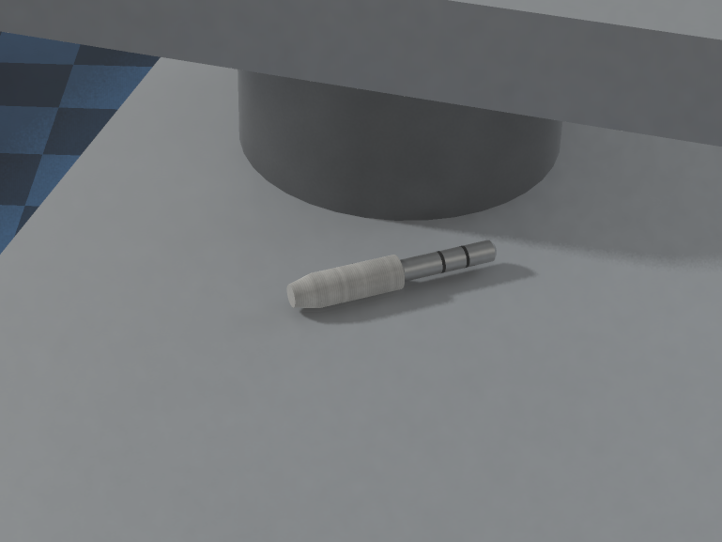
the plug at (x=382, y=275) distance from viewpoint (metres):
0.46
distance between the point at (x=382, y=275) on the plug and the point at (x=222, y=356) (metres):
0.05
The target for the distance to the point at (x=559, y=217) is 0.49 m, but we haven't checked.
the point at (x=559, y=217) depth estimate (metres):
0.5
